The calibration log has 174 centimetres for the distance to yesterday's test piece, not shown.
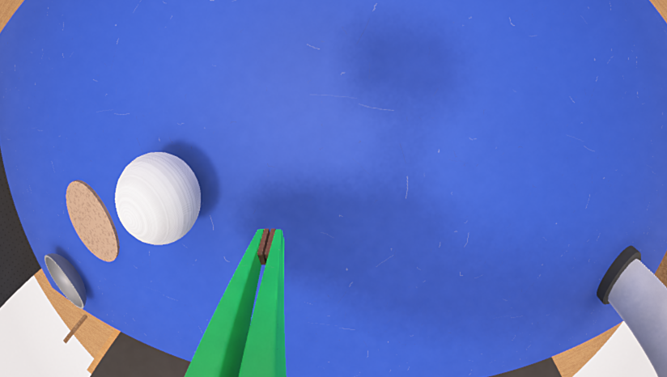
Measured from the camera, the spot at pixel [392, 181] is 15 centimetres away.
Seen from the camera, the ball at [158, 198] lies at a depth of 11 centimetres.
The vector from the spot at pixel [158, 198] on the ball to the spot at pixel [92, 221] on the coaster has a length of 17 centimetres.
